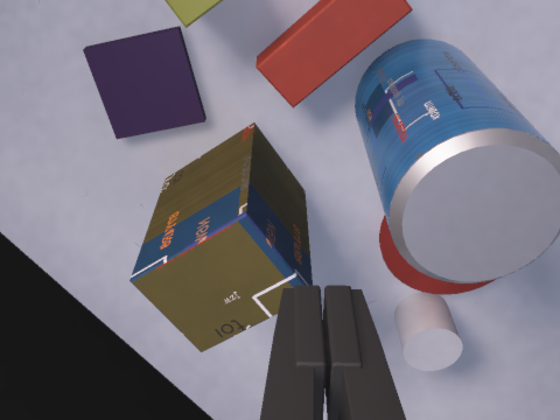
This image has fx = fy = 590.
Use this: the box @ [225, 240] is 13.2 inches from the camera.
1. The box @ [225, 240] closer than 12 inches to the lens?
no
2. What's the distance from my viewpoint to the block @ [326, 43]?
about 15 inches
